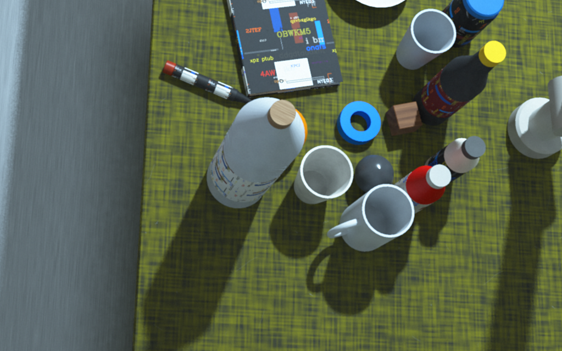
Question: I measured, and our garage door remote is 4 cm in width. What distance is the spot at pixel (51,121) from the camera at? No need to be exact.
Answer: ~203 cm

